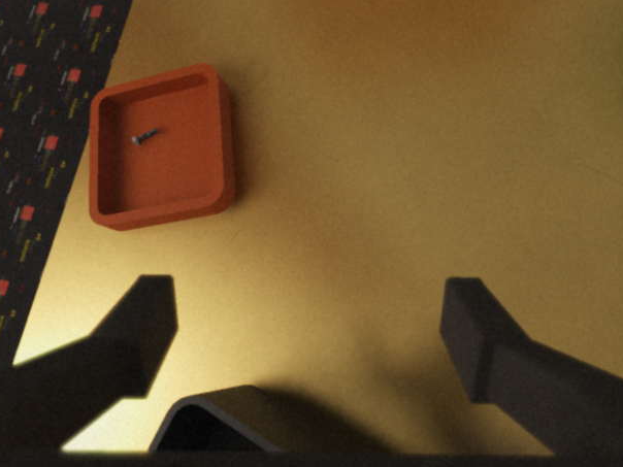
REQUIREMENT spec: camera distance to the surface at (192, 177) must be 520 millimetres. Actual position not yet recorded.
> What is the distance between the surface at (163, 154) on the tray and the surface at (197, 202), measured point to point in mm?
57 millimeters
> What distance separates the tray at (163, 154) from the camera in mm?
335 millimeters
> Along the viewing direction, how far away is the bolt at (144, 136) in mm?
336 millimeters
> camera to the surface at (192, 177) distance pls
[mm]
324 millimeters
